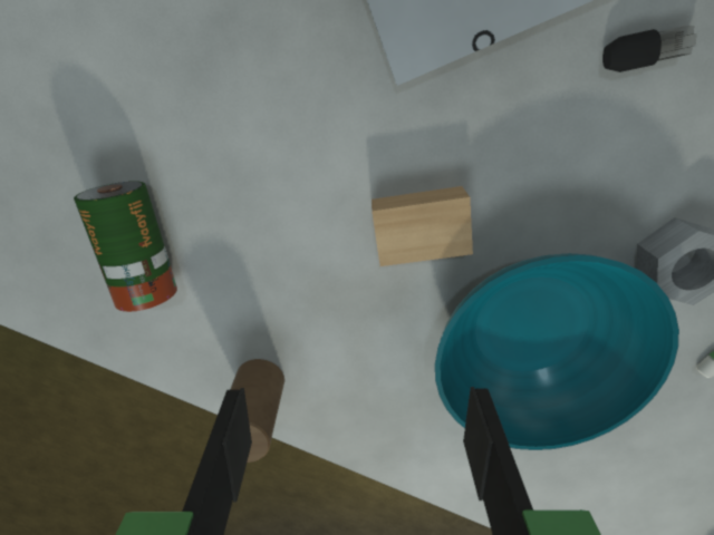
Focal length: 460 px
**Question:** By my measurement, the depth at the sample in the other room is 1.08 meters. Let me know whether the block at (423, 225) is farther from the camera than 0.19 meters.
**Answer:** Yes

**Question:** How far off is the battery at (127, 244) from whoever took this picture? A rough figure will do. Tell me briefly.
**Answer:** In camera coordinates, the battery at (127, 244) has a depth of 0.22 meters.

